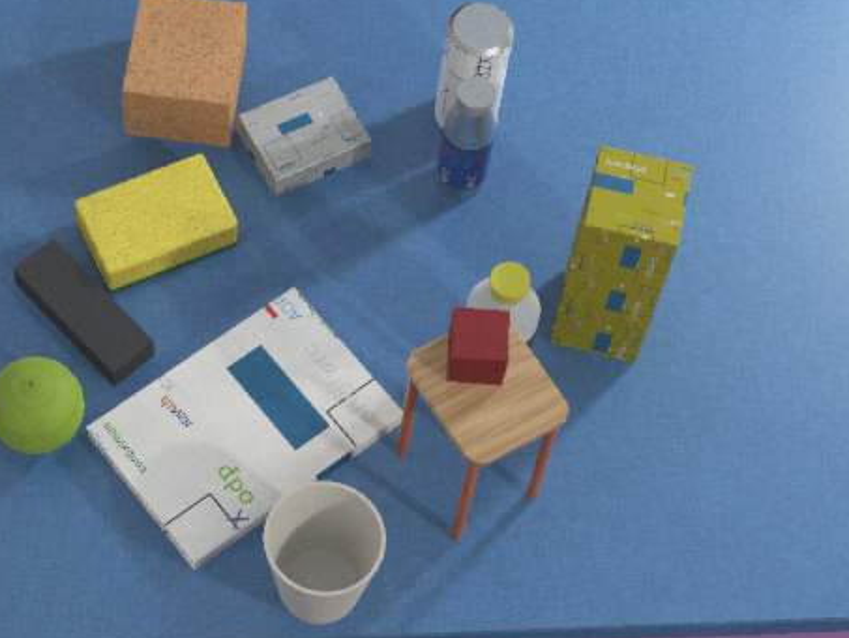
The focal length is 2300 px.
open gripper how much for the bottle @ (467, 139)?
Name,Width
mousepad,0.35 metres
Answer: The width across the bottle @ (467, 139) works out to 0.04 metres.
